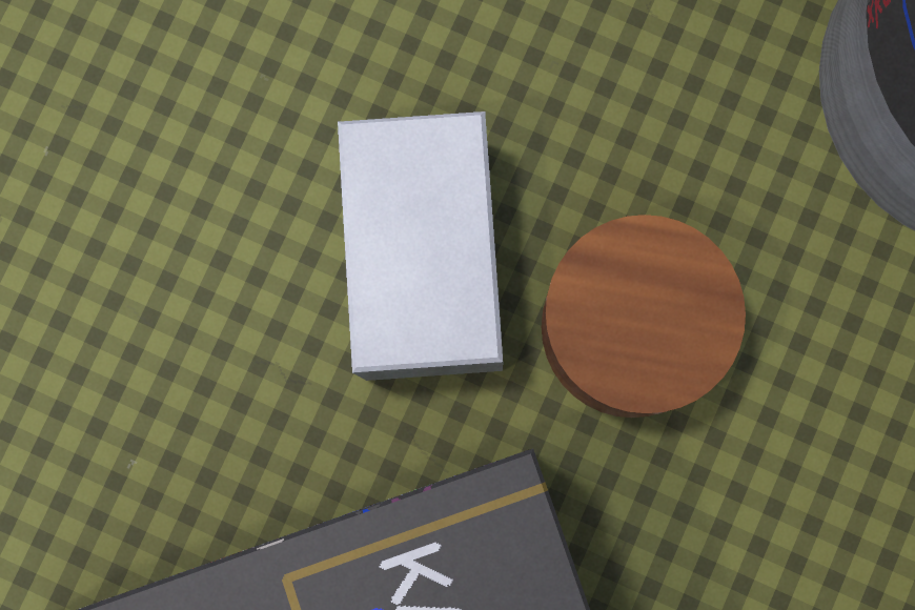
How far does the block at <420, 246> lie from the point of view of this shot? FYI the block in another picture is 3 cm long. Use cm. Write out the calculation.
Actual size ≈ 3.3 cm
Endpoints: (346, 251), (493, 241)
Size in pixels = √((493 − 346)² + (251 − 241)²) = 147 px
Focal length ≈ 1220 px
Distance from the camera = focal length × actual size / size in pixels = 1220 × 3.3 / 147 = 27.4 cm
